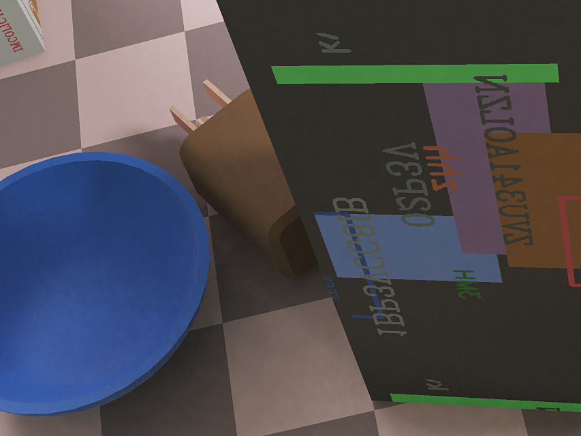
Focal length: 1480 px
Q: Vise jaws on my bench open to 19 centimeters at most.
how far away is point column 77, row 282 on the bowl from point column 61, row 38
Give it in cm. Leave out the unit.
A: 9.9
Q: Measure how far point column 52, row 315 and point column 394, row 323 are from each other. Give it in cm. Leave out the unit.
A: 11.6
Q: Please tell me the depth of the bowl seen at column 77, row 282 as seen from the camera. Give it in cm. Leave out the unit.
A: 42.2
